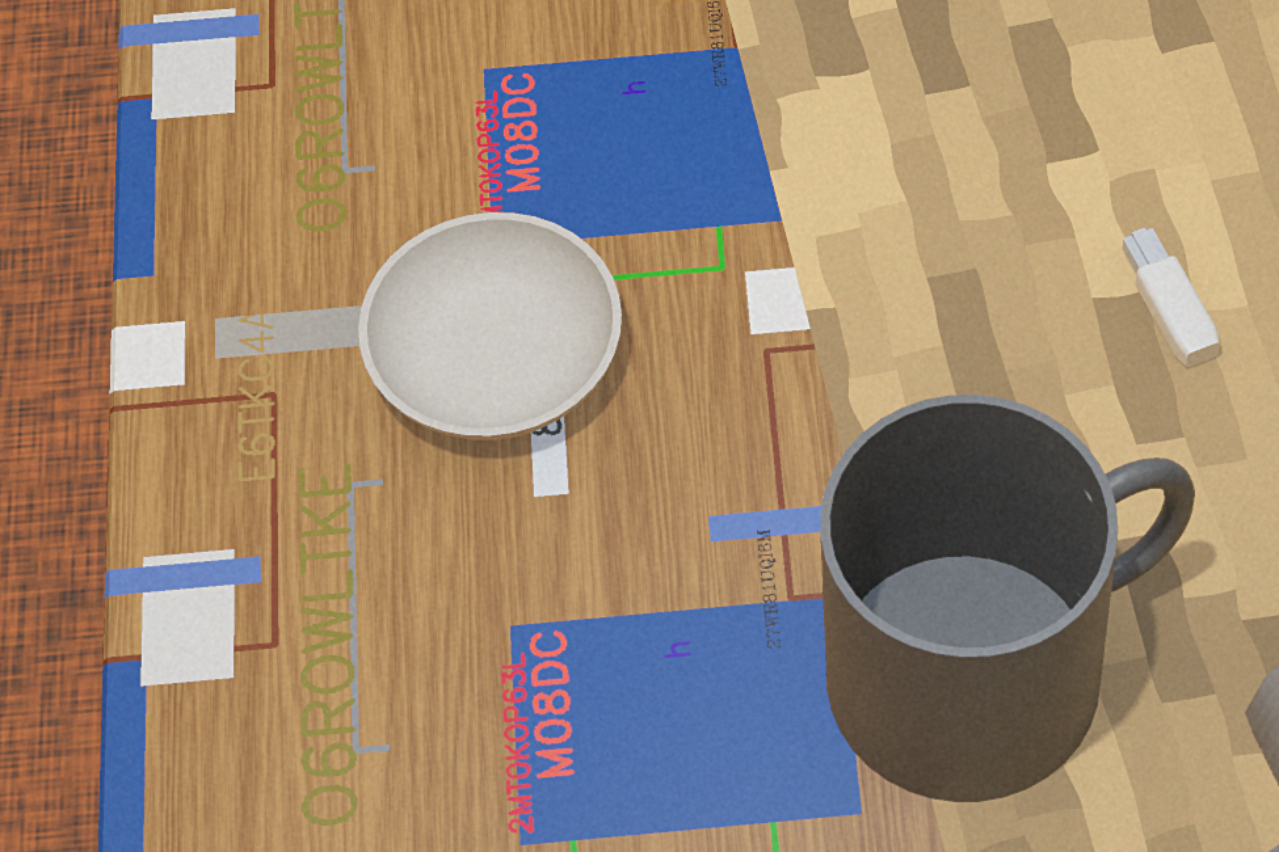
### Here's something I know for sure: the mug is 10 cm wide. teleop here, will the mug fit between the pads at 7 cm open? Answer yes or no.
No

